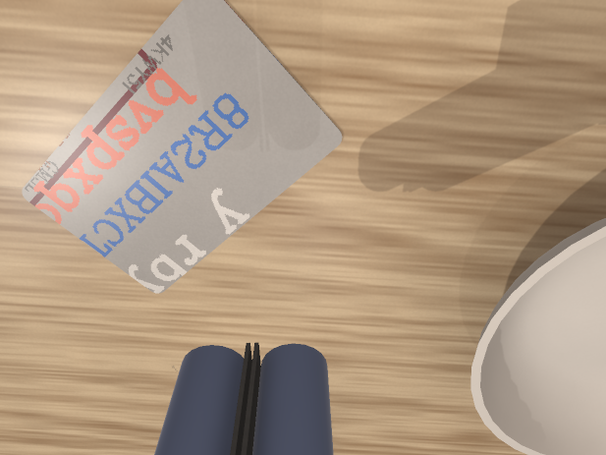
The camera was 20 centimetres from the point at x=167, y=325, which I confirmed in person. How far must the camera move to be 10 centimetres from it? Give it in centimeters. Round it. 10
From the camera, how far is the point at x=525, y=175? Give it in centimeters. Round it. 16
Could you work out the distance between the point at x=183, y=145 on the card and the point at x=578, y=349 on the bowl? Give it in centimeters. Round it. 19
